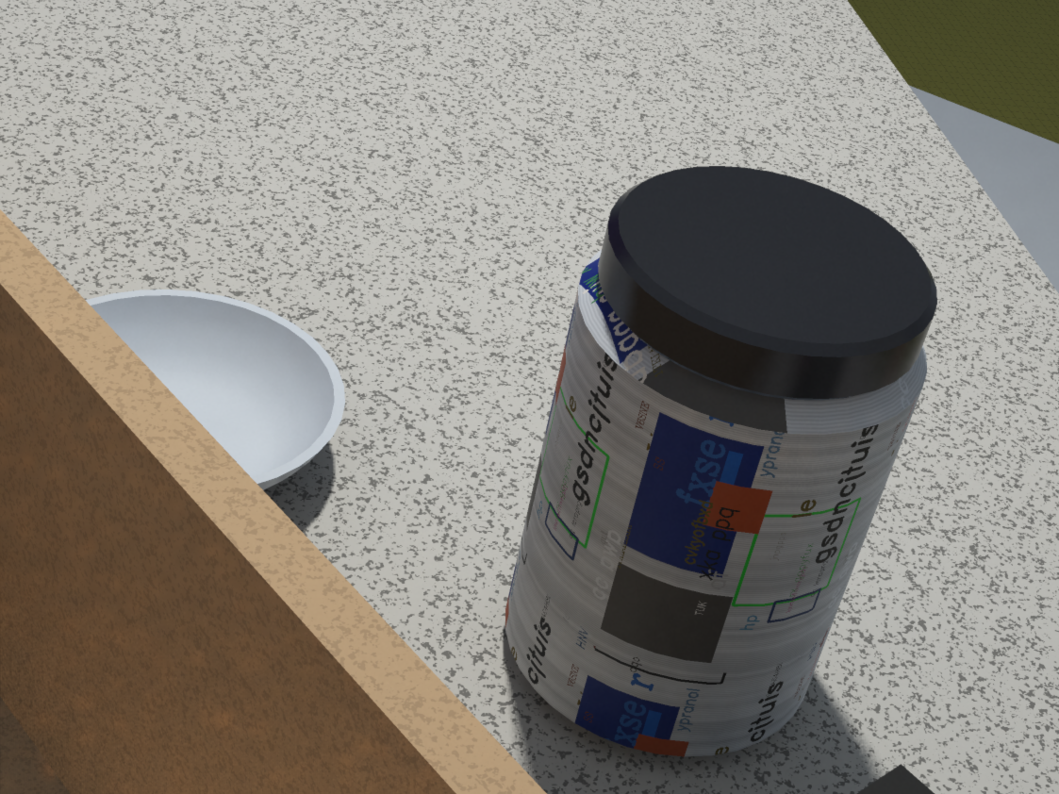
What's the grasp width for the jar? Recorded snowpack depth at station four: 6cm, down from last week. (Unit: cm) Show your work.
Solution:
Distance from the camera: about 40.2 cm
Endpoints: (548, 421), (877, 504)
Size in the image = sqrt((877 - 548)^2 + (504 - 421)^2) = 339 px
Focal length: about 1730 px
Physical size = distance from the camera * size in the image / focal length = 40.2 * 339 / 1730 = 7.9 cm
